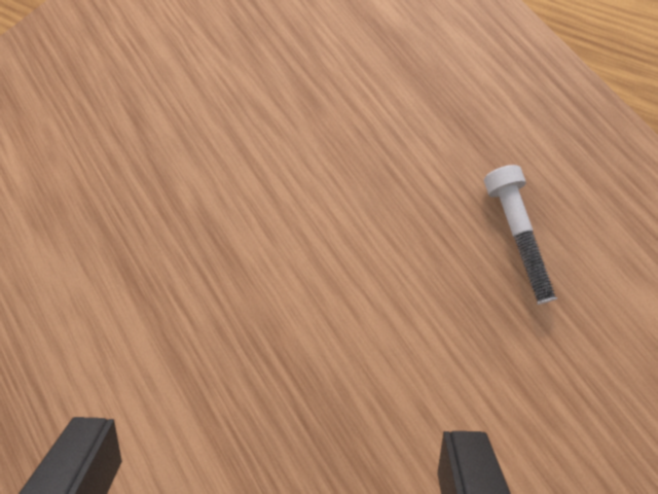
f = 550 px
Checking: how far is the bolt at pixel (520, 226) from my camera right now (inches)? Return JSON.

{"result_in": 6.4}

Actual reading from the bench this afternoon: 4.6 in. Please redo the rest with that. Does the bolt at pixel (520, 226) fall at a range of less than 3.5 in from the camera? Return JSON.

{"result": false}

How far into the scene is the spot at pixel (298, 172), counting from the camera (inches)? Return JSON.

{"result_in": 5.4}

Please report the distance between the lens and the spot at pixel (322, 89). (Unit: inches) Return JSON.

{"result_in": 5.6}

